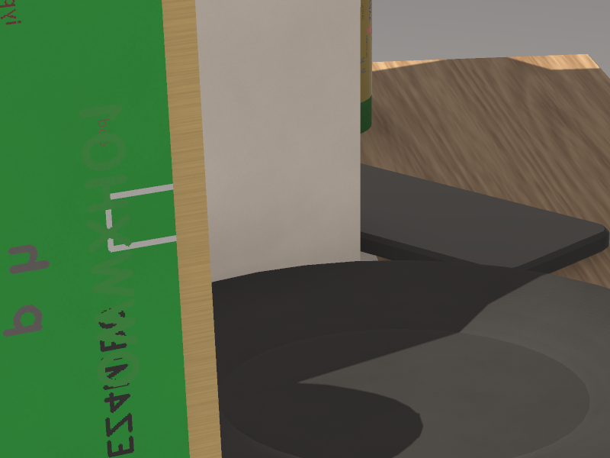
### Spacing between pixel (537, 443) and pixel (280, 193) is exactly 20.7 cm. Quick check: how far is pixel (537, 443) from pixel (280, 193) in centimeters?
20.7 centimetres

